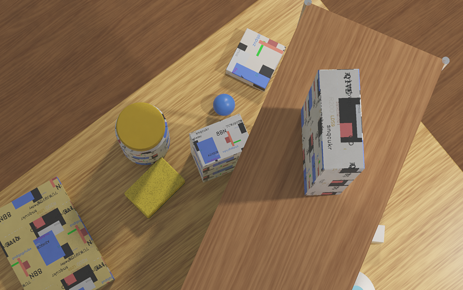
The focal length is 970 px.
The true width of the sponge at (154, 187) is 0.06 metres.
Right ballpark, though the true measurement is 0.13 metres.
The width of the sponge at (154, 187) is 0.13 metres.
